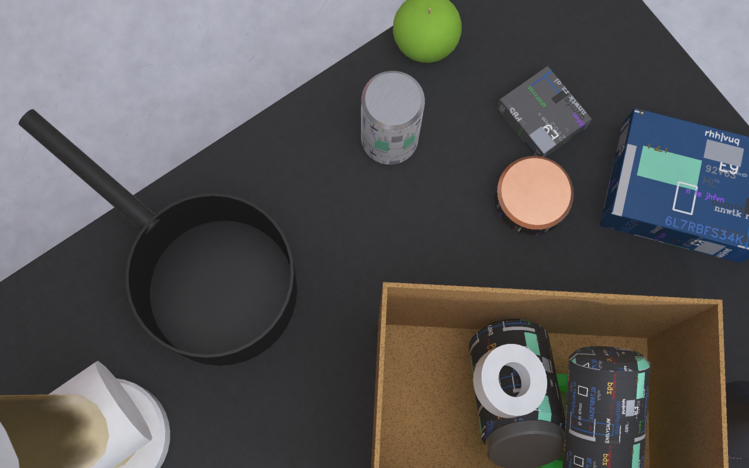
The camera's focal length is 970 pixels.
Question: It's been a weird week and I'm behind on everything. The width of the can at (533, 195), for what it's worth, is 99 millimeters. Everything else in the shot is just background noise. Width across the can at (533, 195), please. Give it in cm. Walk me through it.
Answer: Physical size ≈ 9.9 cm (as stated)
So the width is 9.9 cm.
